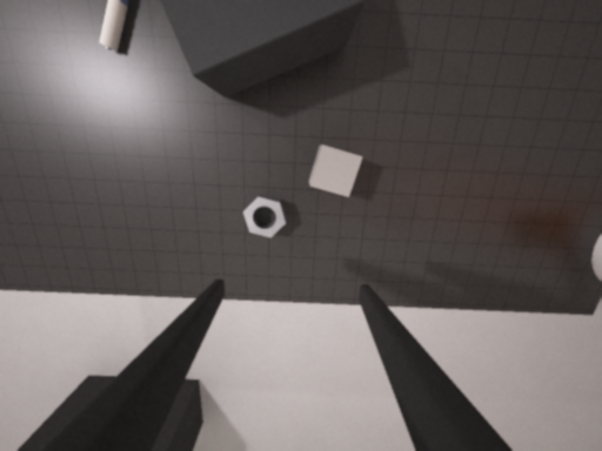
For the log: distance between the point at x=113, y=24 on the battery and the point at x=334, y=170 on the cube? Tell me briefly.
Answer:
Approximately 18.9cm.
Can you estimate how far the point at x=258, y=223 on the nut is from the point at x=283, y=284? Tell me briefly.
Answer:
Roughly 7.1cm.
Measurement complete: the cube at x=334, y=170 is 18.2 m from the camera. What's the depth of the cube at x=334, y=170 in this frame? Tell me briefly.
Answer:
That 18.2 m doesn't fit this picture. I'd estimate 18.2cm.
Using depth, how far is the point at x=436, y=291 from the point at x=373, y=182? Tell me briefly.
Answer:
Straight line: 13.2cm.
